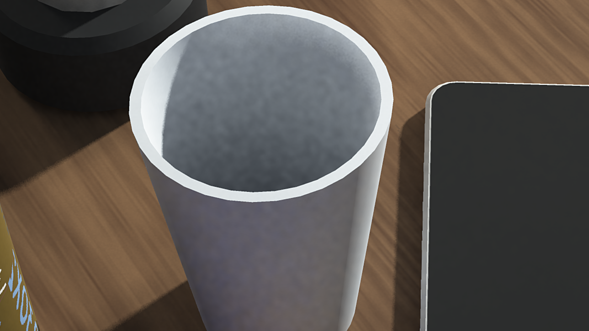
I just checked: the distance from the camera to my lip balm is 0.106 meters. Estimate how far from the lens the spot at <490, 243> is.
0.446 meters
